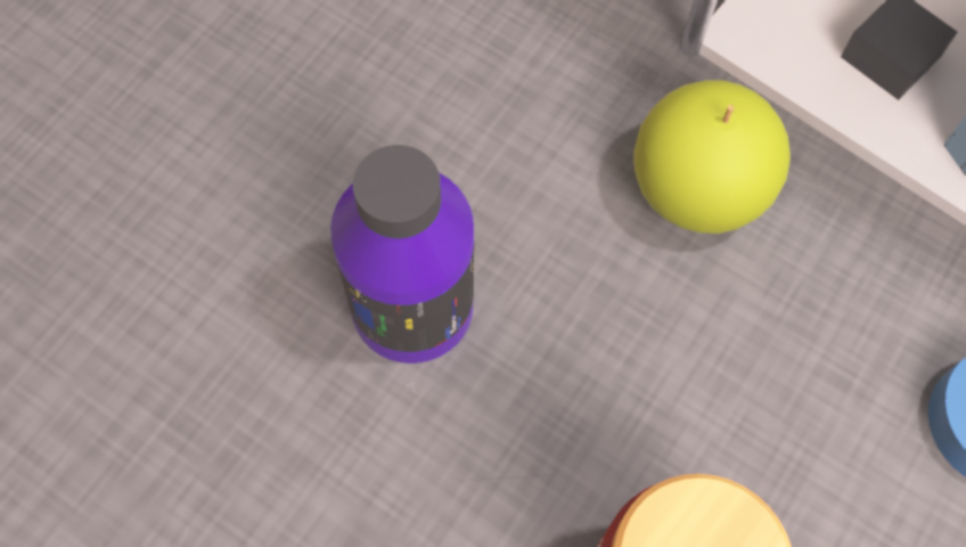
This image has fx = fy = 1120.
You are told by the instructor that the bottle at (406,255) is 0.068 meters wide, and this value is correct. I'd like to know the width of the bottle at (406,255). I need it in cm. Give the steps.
Actual size ≈ 6.8 cm, as given
There's nothing to calculate: the width is 6.8 cm.
